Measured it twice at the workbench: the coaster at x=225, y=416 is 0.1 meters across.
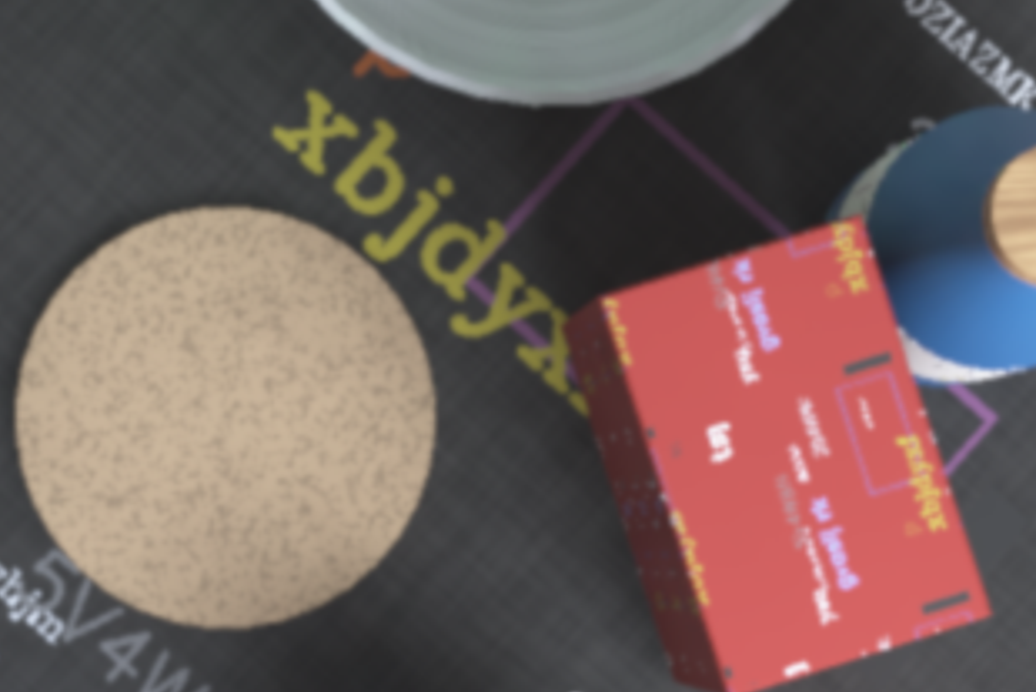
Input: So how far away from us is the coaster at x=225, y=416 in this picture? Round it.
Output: 1.4 meters
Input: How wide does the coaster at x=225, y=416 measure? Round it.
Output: 0.1 meters
